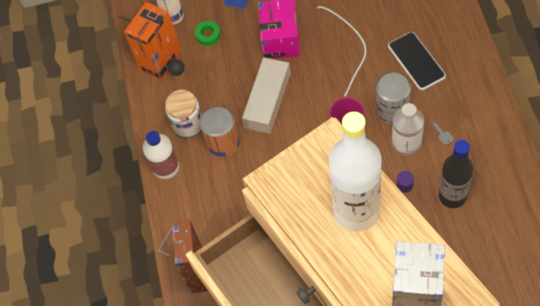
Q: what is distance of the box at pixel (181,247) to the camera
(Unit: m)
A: 1.8m
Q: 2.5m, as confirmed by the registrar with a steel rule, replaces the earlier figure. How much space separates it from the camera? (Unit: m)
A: 2.5m
